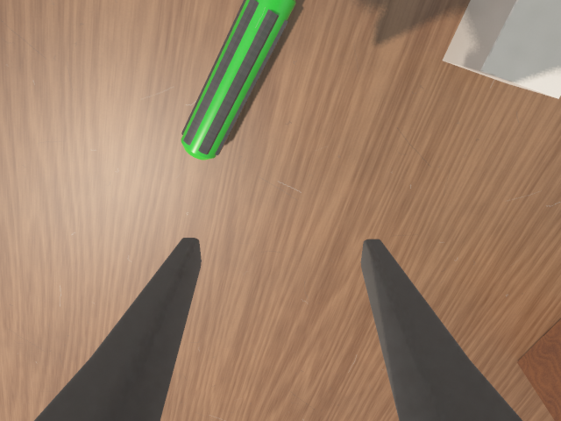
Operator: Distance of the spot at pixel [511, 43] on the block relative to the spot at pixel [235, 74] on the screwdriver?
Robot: The distance is about 3.8 in.
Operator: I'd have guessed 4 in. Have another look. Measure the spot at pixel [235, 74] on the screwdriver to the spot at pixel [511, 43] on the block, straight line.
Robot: Around 3.8 in, point to point.
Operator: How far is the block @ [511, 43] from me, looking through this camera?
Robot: Around 5 in.
